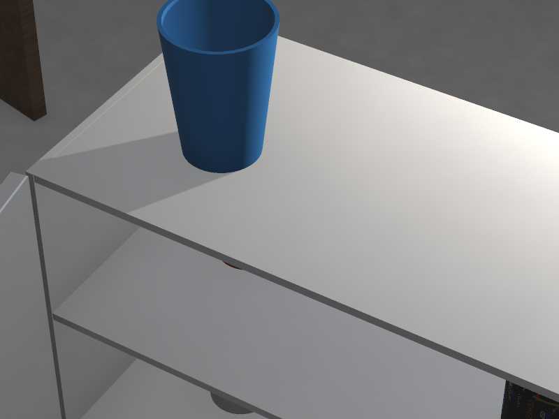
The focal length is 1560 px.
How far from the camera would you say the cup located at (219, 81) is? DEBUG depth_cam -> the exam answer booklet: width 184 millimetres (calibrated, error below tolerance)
About 1004 millimetres
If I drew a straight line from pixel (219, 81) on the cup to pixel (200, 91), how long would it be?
About 17 millimetres
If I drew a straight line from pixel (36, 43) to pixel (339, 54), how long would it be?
About 637 millimetres
